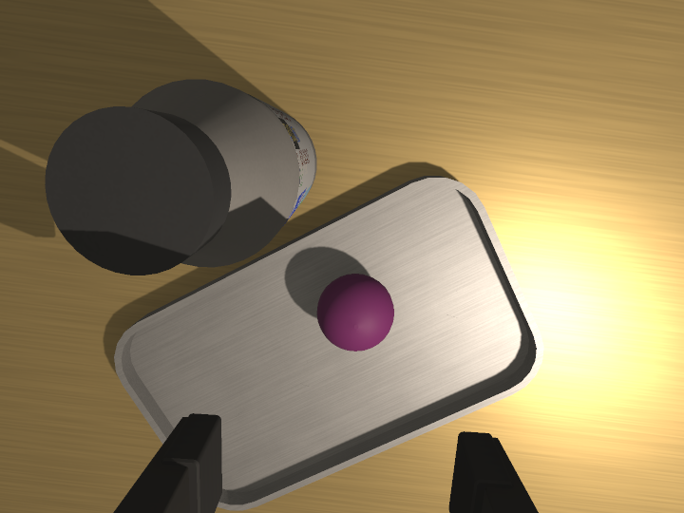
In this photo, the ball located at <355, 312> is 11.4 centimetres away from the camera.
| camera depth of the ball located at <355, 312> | 11.4 centimetres |
